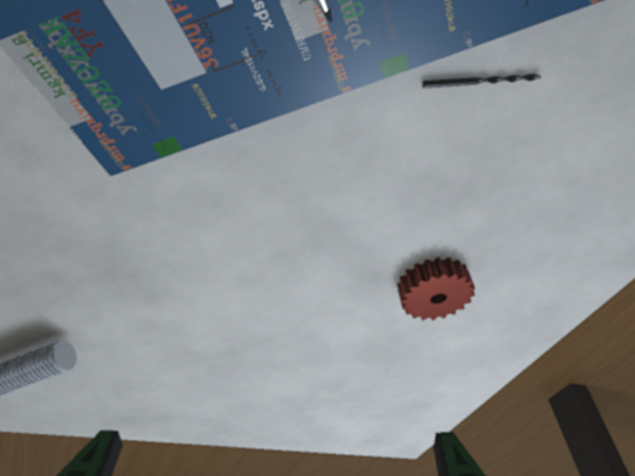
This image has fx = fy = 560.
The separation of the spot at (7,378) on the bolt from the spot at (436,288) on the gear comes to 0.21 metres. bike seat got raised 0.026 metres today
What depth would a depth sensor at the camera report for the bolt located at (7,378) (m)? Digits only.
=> 0.273
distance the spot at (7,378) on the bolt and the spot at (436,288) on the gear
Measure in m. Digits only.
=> 0.21
